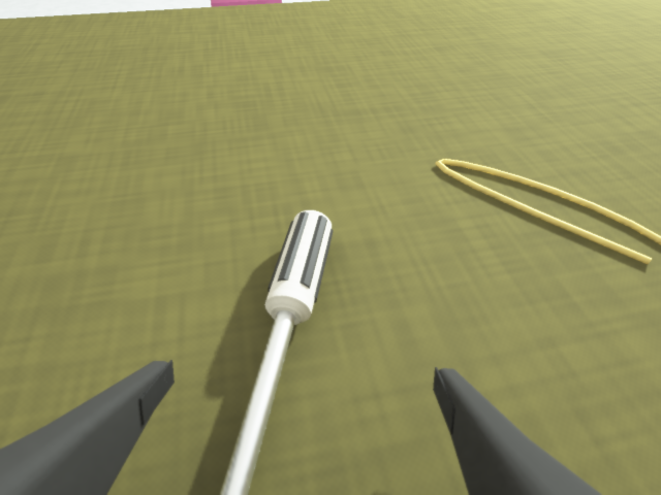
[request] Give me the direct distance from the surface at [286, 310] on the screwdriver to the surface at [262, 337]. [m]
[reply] 0.017 m
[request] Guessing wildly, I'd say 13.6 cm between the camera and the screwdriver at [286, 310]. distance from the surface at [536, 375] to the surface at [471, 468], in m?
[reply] 0.068 m
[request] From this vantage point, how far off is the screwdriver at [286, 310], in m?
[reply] 0.146 m
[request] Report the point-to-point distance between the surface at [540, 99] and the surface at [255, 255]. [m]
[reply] 0.242 m
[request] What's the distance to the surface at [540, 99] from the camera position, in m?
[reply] 0.292 m
